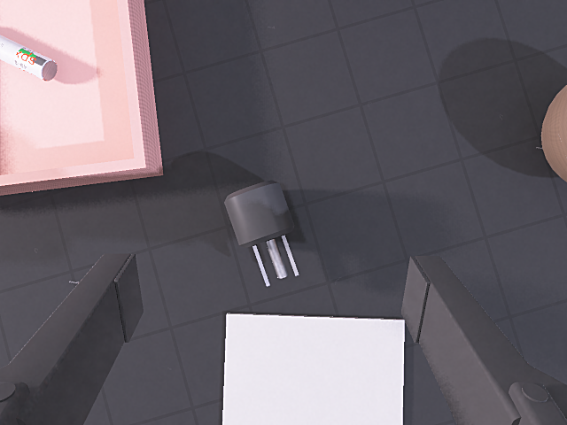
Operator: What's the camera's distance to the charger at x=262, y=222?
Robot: Approximately 16 centimetres.
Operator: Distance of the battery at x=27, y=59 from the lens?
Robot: Approximately 19 centimetres.
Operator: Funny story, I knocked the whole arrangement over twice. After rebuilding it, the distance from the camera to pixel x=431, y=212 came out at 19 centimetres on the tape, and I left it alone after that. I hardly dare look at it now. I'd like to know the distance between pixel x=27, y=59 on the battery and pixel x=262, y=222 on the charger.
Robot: Approximately 13 centimetres.
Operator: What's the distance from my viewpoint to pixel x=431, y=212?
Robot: 19 centimetres.
